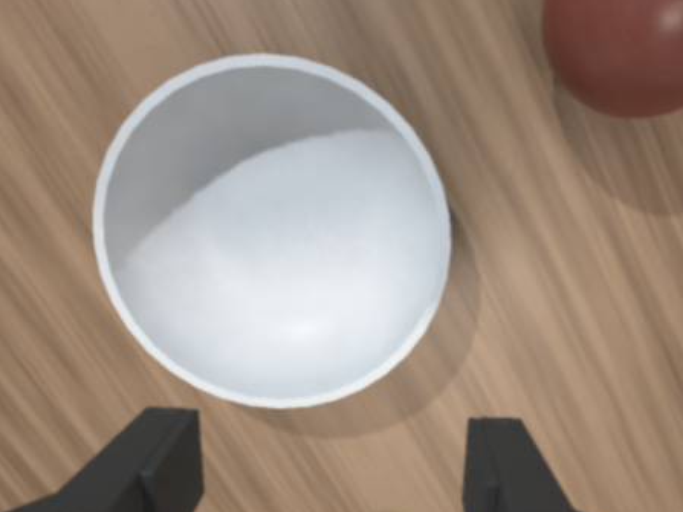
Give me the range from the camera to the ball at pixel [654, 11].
Roughly 12.2cm.
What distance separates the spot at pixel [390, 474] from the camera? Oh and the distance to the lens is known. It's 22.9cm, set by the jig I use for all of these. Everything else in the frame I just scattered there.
22.9cm.
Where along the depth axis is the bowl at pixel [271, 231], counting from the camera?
Roughly 20.8cm.
